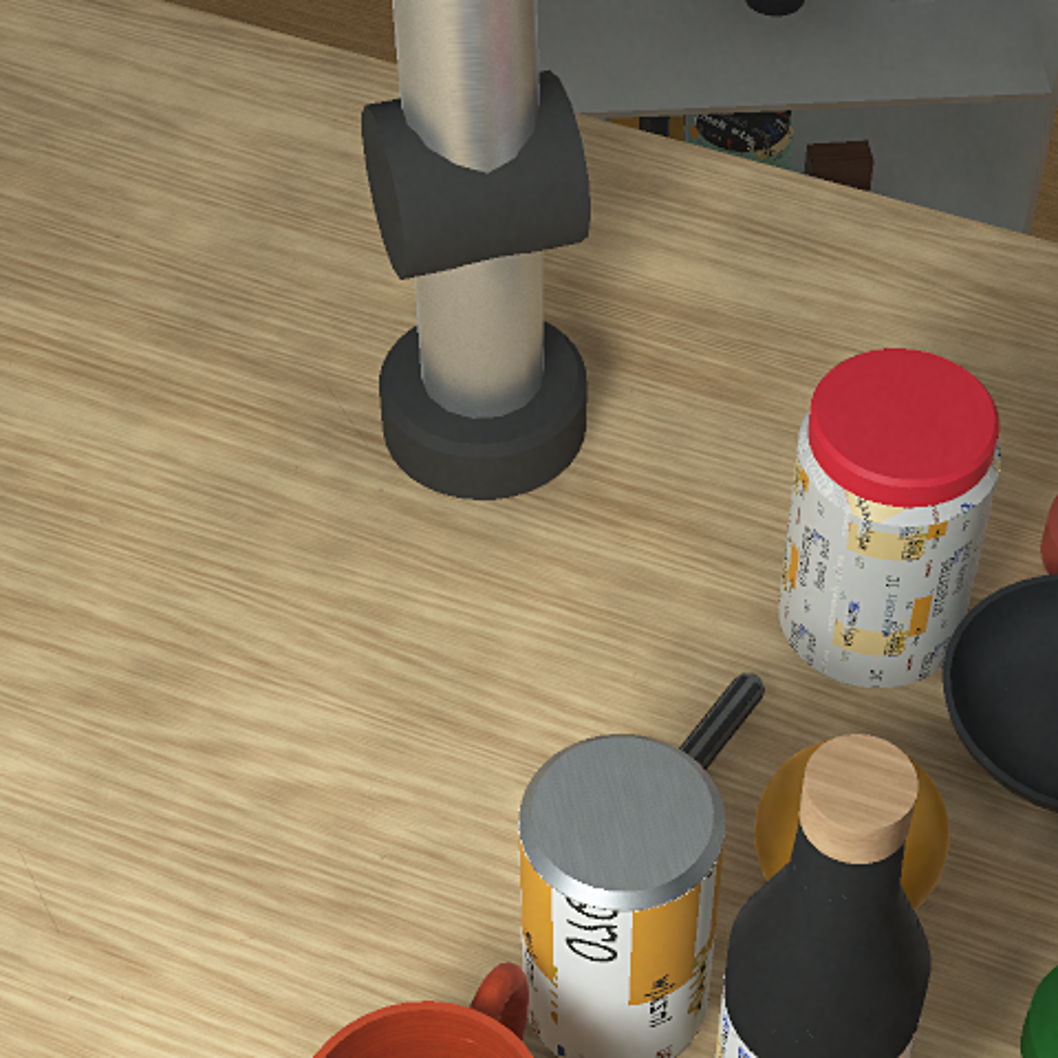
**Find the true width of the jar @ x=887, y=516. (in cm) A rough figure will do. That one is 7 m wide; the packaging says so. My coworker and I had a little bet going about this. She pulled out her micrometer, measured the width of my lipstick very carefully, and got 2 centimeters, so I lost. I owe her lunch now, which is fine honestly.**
Roughly 7 centimeters. The 7 m figure must have the wrong number or unit.

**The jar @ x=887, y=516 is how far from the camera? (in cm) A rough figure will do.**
~82 centimeters

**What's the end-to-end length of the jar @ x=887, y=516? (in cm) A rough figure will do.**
~14 centimeters

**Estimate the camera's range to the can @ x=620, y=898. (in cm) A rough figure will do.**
~70 centimeters

